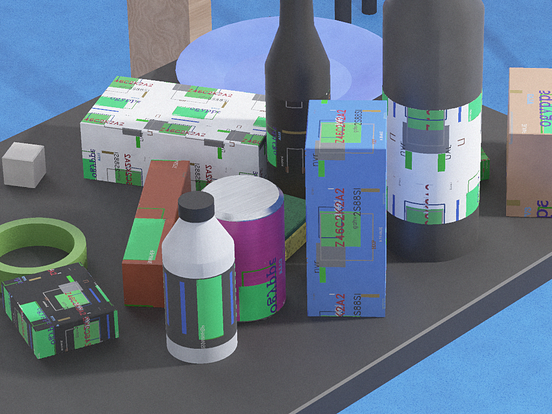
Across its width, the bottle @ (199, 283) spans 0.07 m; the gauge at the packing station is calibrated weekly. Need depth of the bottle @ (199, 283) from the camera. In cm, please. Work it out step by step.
Physical size = 7.0 cm, as given
Endpoints: (163, 278), (234, 275)
Apparent size = √((234 − 163)² + (278 − 275)²) = 71 px
Focal length ≈ 2390 px
Depth = focal length × physical size / apparent size = 2390 × 7.0 / 71 = 235.6 cm
